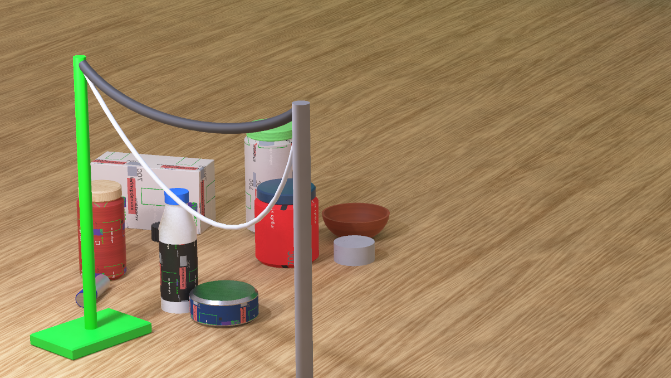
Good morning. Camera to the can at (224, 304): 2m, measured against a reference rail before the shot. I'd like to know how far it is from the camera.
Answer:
It's 2m away.
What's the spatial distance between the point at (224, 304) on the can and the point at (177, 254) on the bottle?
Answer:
0.07m
